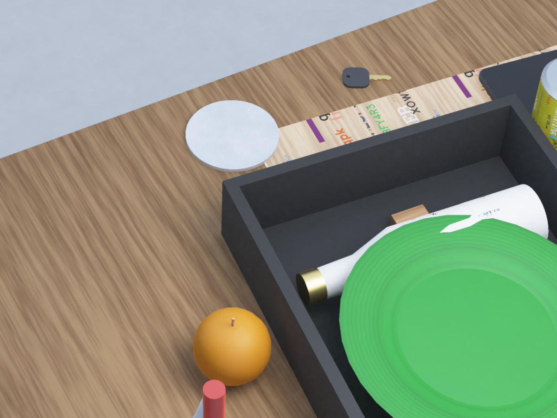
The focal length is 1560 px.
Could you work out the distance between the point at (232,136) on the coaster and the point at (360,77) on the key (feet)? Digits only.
0.5
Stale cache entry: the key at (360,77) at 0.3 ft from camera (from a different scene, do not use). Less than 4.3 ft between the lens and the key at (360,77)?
no
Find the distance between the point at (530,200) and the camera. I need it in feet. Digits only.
4.6
